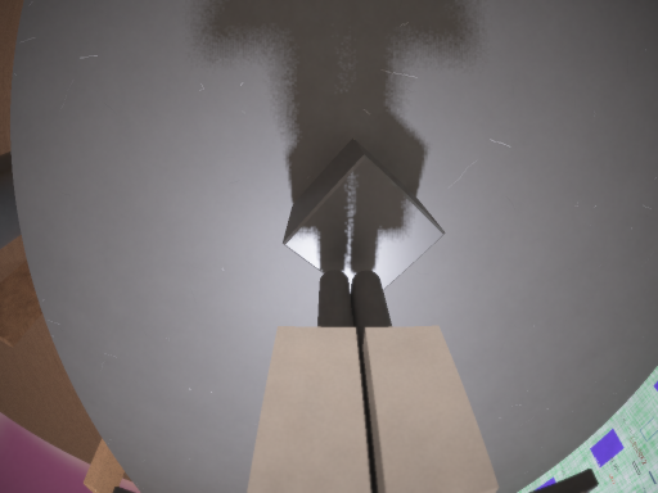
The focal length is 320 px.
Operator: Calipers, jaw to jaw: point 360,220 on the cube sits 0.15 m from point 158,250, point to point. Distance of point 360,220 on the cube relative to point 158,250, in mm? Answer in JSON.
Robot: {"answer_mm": 150}
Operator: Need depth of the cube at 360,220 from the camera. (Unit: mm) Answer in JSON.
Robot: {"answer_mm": 136}
